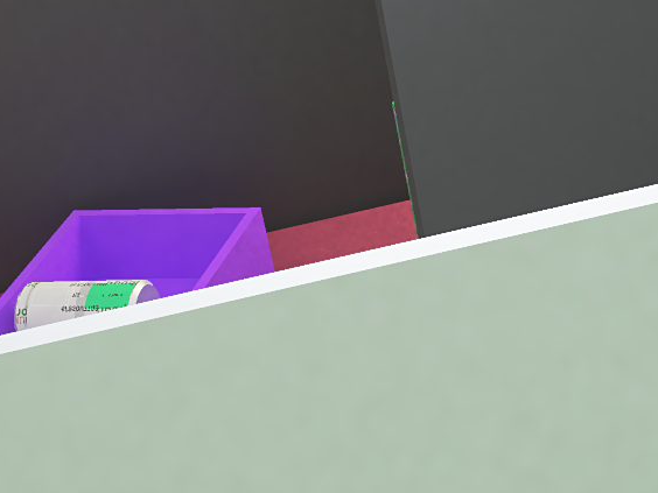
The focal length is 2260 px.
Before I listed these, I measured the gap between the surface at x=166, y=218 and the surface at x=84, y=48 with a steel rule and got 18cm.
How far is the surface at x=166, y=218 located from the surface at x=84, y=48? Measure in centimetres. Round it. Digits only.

18

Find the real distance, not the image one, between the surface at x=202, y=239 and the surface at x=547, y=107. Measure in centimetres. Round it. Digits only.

63

